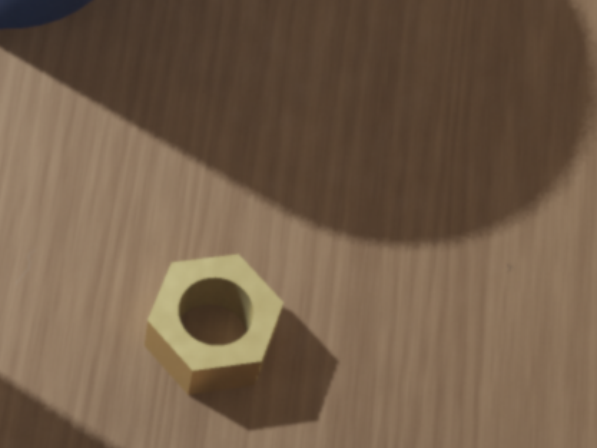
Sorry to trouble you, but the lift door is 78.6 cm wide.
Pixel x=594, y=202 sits 41 cm from the camera.
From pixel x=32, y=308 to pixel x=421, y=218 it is 9.2 cm.
